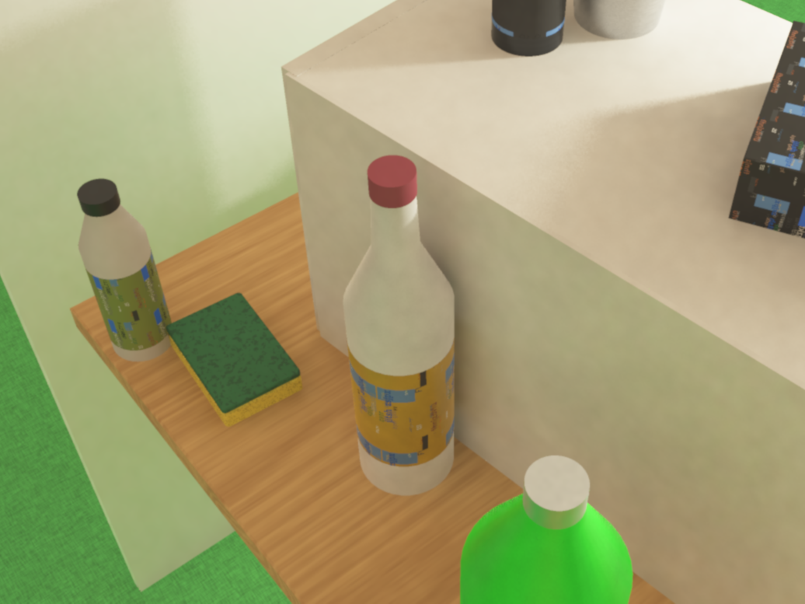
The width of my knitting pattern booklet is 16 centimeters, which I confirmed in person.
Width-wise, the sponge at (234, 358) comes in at 8 centimeters.
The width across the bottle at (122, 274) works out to 5 centimeters.
